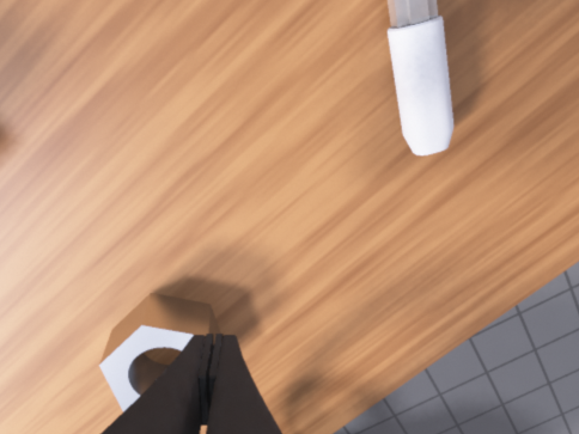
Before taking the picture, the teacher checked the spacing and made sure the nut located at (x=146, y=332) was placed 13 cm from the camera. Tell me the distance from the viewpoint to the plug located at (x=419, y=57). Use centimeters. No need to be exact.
That's 12 cm.
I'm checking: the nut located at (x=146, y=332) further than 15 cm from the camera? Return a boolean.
false
